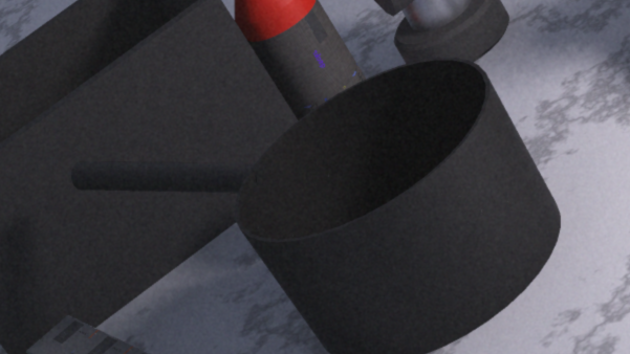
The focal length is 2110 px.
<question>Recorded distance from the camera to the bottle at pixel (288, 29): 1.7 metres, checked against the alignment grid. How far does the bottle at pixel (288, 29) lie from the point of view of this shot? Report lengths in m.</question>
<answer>1.7 metres</answer>
